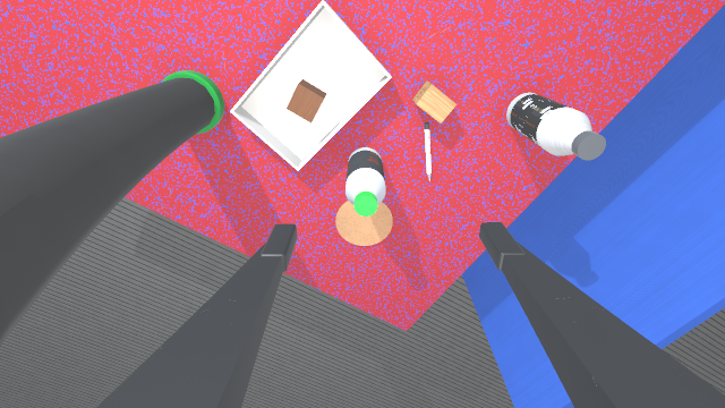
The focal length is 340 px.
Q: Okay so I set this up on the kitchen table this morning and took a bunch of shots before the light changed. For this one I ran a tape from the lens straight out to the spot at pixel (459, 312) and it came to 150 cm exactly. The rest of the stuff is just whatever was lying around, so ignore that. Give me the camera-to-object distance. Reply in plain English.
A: It's 150 cm.
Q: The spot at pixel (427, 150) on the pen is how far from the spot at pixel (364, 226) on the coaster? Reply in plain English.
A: I get 13 cm.
